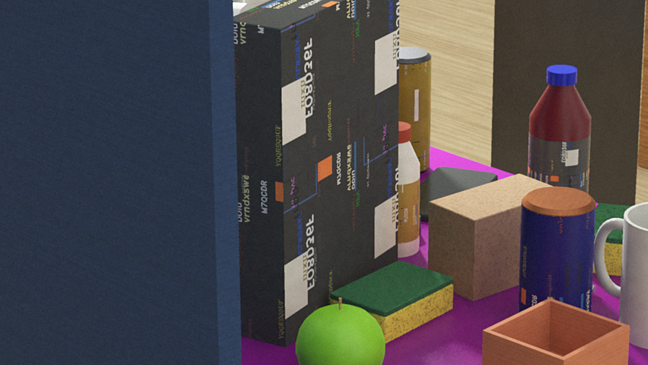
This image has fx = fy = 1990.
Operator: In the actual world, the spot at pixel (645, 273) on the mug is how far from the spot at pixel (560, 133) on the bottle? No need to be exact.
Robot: approx. 28 centimetres
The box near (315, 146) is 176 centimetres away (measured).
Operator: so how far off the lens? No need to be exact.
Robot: 176 centimetres
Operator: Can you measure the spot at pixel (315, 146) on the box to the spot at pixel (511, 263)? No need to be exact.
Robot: approx. 25 centimetres
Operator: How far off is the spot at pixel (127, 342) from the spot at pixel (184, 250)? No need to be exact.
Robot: approx. 12 centimetres
